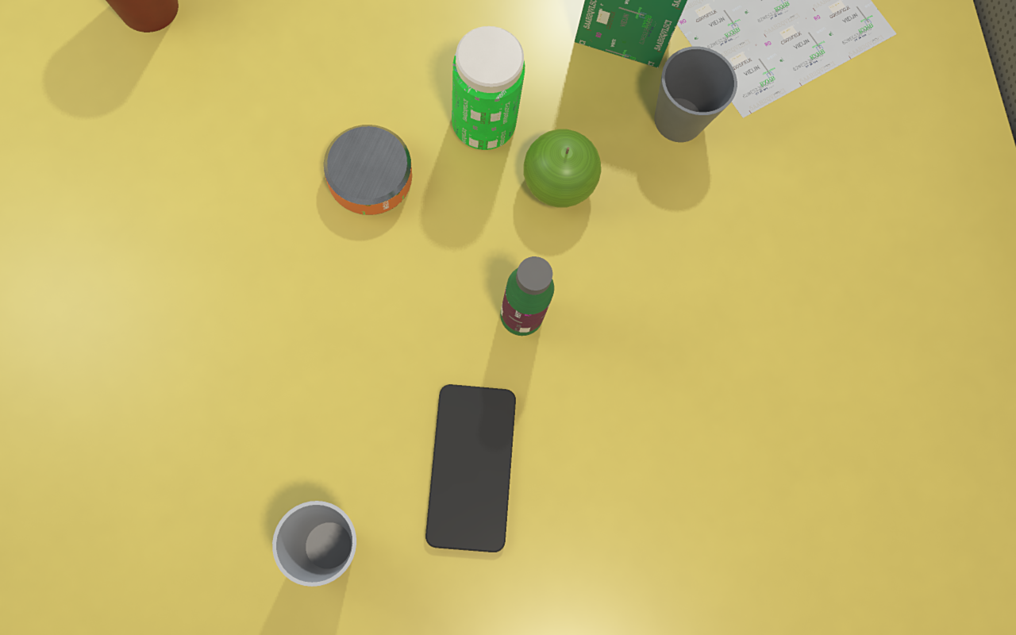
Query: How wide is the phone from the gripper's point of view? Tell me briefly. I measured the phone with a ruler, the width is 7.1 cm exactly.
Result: 7.1 cm wide.
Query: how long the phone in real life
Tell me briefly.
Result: 14.9 cm.
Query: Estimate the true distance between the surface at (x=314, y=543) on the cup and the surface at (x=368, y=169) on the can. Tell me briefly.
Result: Straight line: 35.4 cm.
